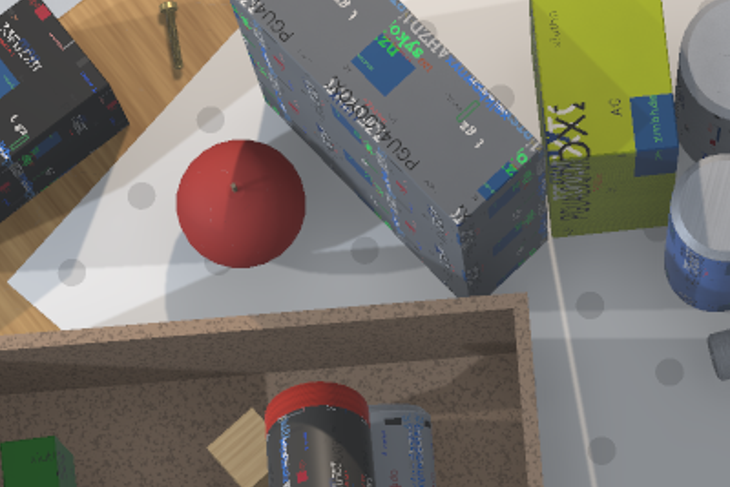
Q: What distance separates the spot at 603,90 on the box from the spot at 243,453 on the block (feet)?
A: About 0.9 ft.
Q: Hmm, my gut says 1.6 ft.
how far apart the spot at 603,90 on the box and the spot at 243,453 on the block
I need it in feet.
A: They're about 0.9 ft apart.
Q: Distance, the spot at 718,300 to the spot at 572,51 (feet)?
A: Roughly 0.6 ft.
